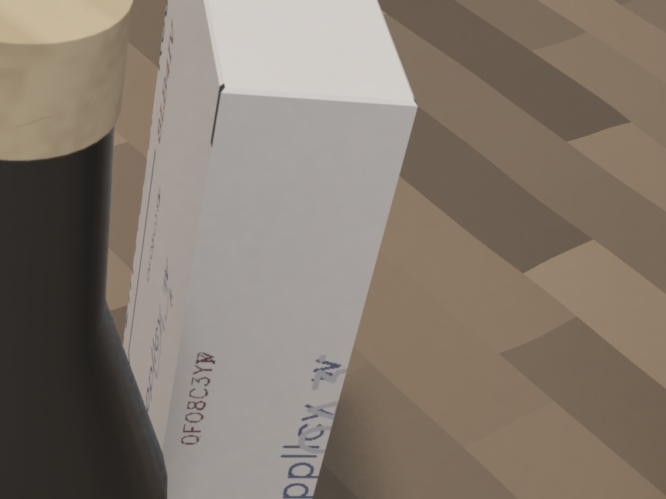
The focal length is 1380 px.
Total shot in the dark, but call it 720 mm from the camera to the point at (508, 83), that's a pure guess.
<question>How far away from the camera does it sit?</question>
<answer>647 mm</answer>
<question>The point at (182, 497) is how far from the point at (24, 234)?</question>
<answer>175 mm</answer>
